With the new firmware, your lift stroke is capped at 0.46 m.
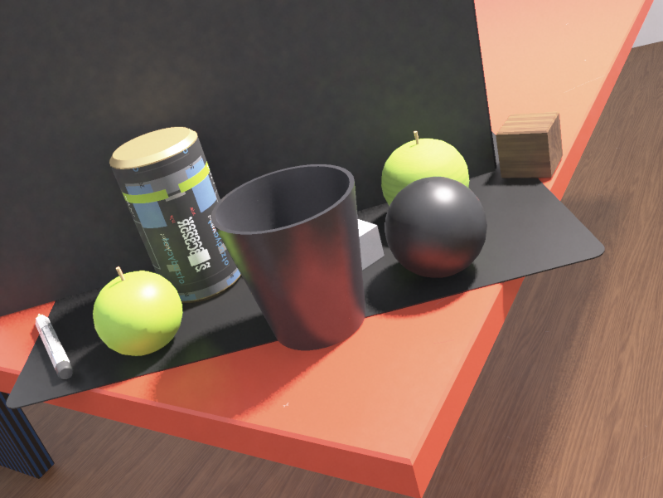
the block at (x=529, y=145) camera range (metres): 0.558
